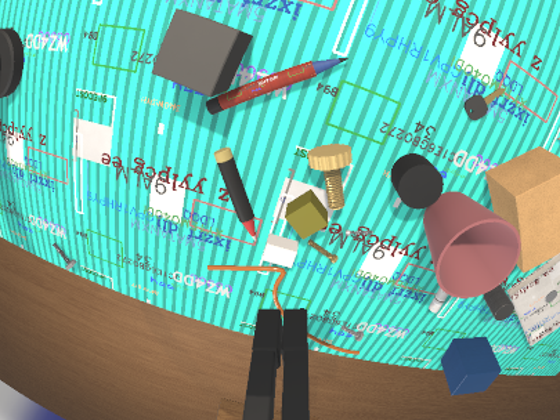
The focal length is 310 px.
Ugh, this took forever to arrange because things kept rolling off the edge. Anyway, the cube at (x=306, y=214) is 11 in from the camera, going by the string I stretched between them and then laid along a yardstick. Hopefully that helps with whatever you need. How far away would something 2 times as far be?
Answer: That comes to 22 in.
